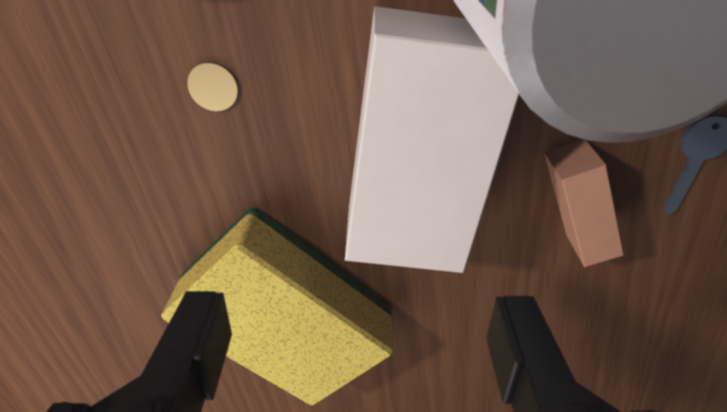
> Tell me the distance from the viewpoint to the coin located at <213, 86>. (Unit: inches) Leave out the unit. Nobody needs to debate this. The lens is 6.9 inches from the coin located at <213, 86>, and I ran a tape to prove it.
6.9
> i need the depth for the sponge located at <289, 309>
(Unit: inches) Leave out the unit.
7.9
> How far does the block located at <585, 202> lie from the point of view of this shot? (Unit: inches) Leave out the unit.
6.9
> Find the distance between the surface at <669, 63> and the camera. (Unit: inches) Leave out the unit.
2.6
